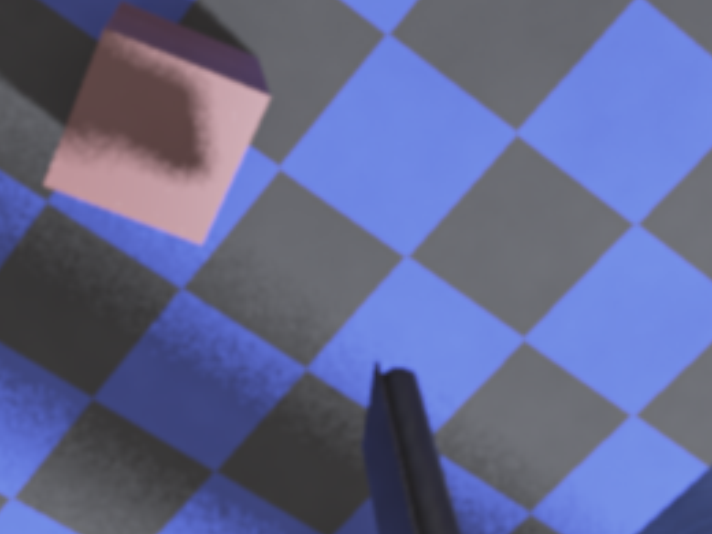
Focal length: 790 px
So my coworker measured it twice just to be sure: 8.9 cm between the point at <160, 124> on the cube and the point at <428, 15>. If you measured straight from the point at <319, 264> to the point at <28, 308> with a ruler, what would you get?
~9.4 cm
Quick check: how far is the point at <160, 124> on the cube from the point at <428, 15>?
8.9 cm
